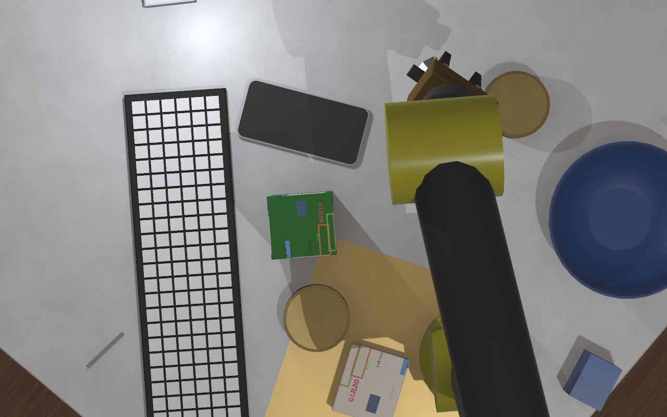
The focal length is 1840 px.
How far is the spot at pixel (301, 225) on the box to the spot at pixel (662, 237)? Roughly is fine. I get 50 centimetres.
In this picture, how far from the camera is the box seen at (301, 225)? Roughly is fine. Maybe 217 centimetres.
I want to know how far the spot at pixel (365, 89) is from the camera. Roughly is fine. Roughly 236 centimetres.
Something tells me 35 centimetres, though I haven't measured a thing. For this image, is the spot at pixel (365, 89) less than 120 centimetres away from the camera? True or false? false
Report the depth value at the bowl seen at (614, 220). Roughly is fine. It's about 236 centimetres away.
